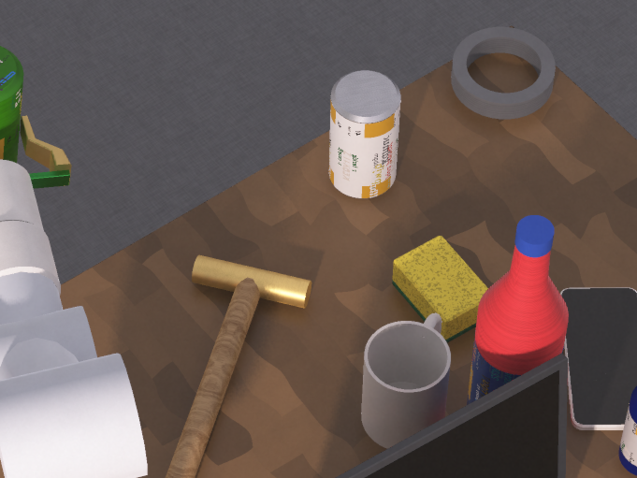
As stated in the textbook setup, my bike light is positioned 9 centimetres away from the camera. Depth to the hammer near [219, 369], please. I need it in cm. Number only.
202
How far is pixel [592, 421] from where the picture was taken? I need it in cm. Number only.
201
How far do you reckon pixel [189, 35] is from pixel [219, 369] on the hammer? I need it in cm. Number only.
126
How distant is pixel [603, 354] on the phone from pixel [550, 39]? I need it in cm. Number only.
122
